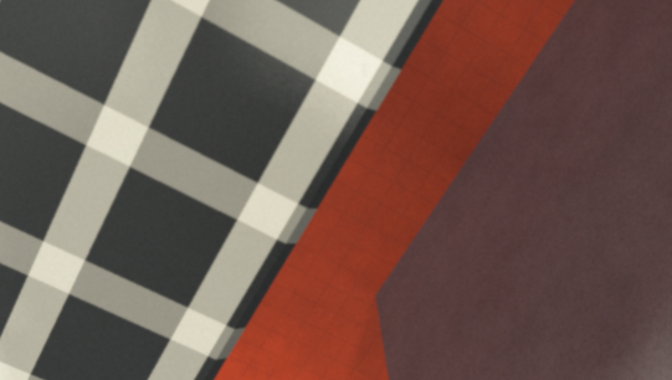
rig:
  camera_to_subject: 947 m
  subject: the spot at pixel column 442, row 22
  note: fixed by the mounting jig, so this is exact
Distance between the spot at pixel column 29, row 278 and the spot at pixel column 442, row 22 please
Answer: 873 millimetres
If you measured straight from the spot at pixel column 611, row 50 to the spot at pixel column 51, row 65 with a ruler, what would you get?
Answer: 760 millimetres
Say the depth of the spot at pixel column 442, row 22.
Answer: About 947 millimetres, going by the photo. Is 947 m a typo?
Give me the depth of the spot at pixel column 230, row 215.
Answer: 121 millimetres
